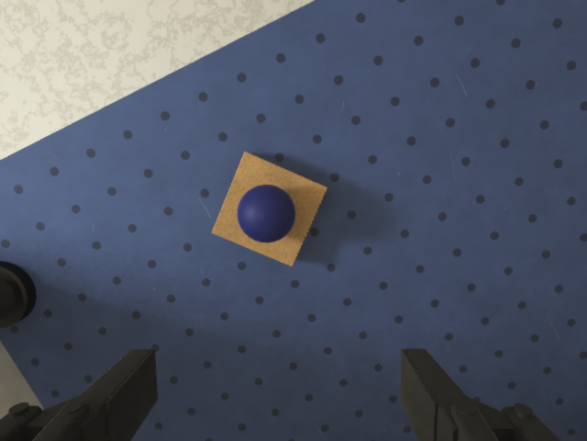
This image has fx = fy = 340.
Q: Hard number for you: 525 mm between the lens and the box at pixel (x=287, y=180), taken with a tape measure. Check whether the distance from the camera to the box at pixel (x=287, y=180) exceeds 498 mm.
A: yep
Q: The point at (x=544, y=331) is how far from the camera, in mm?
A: 613 mm.
